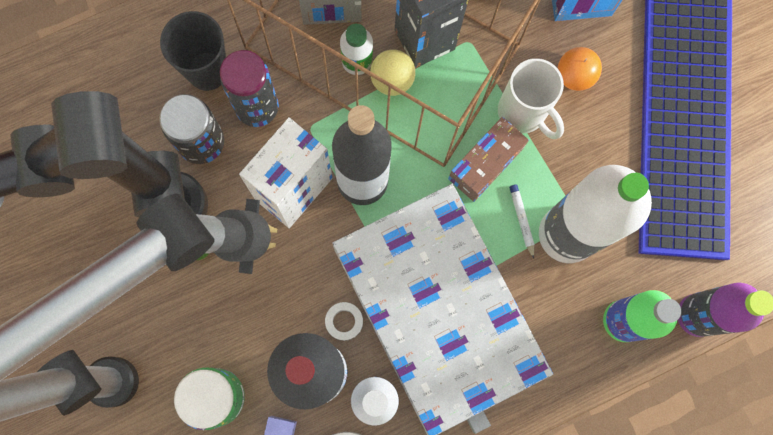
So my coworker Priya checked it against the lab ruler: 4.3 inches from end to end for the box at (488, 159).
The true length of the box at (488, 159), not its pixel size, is 4.3 inches.
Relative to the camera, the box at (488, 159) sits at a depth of 43.3 inches.
